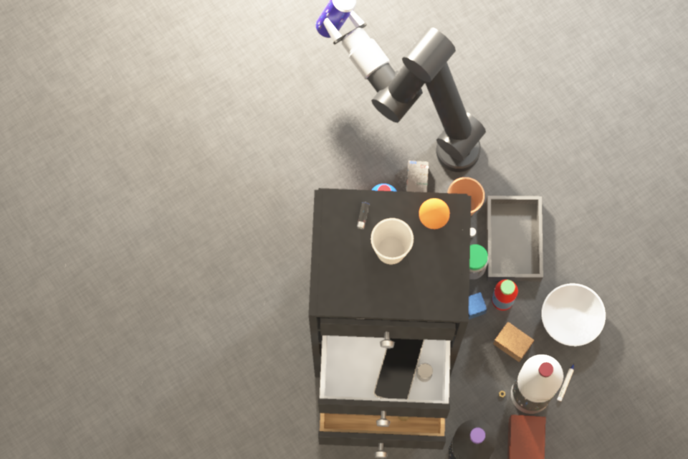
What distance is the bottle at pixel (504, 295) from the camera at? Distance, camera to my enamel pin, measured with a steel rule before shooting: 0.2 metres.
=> 3.73 metres.
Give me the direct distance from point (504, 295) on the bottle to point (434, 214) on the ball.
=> 0.63 metres.
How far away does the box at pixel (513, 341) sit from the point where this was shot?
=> 3.77 metres.
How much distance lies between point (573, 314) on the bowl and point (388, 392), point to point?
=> 0.64 metres.
